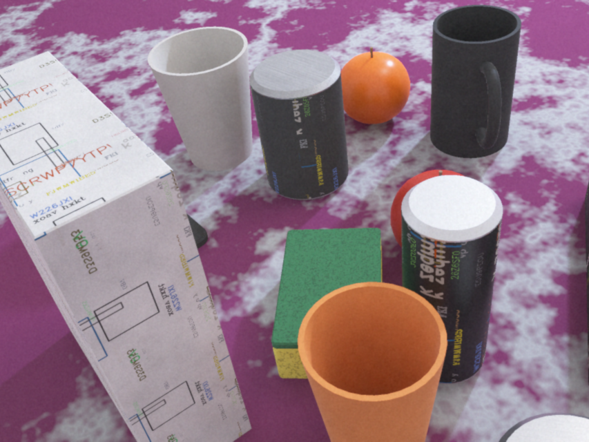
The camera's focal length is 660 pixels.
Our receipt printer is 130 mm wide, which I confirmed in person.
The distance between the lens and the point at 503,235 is 514 mm.
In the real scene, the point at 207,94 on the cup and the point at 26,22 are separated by 532 mm, point to point.
